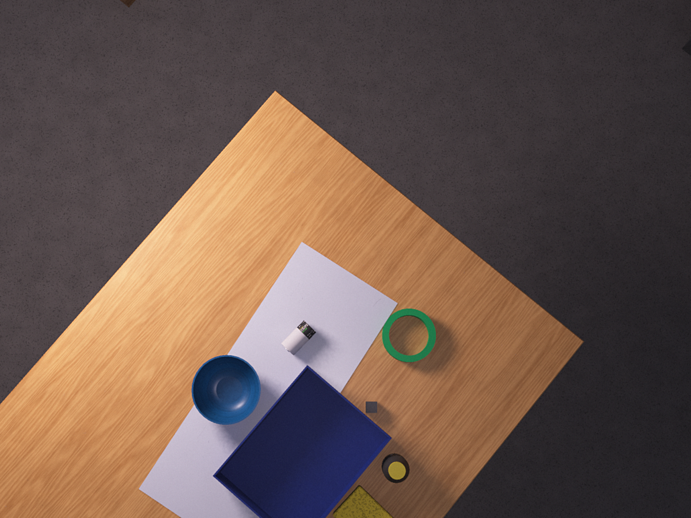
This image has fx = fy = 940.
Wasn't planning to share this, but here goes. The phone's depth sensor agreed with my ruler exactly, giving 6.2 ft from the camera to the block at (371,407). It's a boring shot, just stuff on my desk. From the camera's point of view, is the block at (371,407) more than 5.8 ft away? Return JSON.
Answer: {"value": true}
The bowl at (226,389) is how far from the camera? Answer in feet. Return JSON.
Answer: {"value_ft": 6.3}
